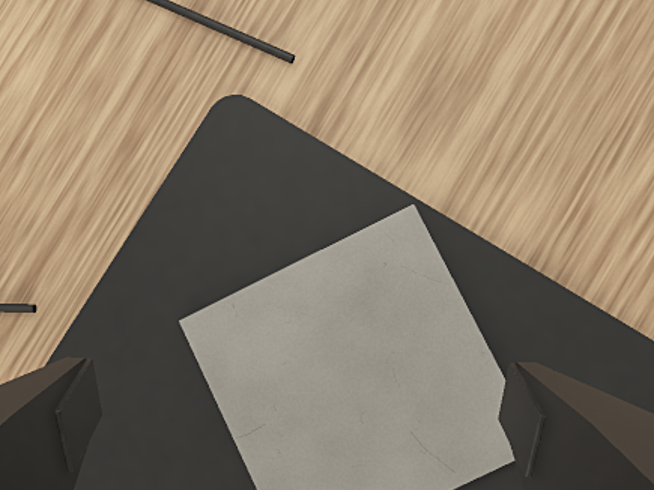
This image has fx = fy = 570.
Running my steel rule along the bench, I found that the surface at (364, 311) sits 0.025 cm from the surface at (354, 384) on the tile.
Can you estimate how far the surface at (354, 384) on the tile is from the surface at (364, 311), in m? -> Roughly 0.025 meters. The 0.025 cm figure must have the wrong number or unit.
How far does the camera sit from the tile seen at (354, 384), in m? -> 0.191 meters
